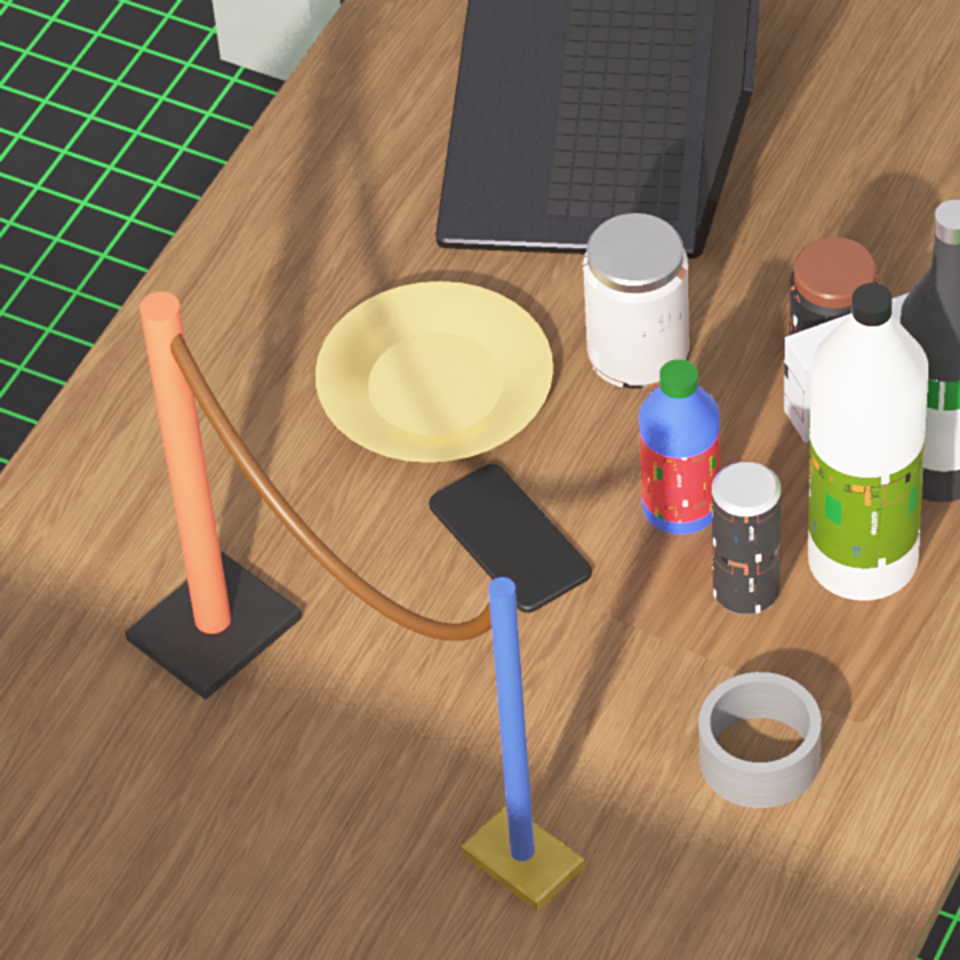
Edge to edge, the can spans 5cm.
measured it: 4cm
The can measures 4cm across.
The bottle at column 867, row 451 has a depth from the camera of 240cm.
